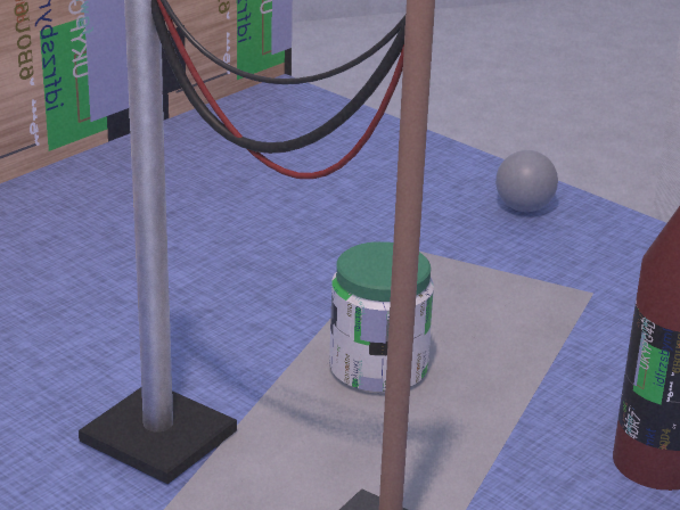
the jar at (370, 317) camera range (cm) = 125.4
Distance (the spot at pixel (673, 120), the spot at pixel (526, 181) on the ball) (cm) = 175.1
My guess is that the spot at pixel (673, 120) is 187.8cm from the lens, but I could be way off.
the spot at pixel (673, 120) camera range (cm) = 321.8
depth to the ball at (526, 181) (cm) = 156.3
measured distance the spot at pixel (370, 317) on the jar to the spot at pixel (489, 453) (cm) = 15.1
